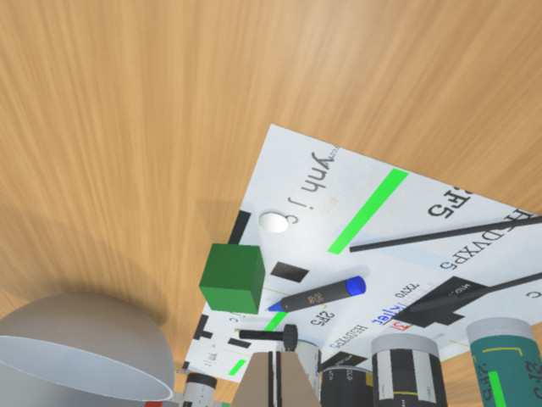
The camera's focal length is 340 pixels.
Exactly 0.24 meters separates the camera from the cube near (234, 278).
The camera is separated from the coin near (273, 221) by 0.23 meters.
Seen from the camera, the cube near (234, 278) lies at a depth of 0.24 meters.
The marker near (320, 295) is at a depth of 0.277 meters.
